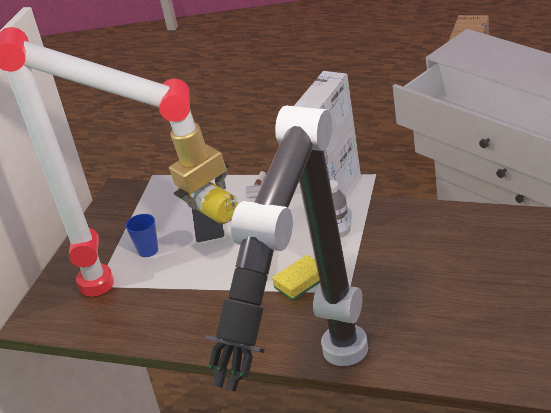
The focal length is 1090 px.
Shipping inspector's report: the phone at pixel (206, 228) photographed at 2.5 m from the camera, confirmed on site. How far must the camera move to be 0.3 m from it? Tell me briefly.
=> It works out to 2.2 m.
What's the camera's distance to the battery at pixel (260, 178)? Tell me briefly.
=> The depth is 2.62 m.
